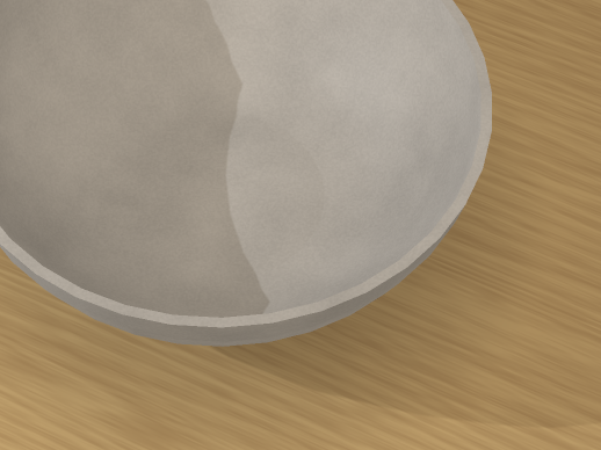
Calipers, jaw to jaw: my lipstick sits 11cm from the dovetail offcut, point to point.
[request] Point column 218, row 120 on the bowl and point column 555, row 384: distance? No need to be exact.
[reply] Around 13cm.
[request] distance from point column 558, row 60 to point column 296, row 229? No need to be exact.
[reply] Around 10cm.
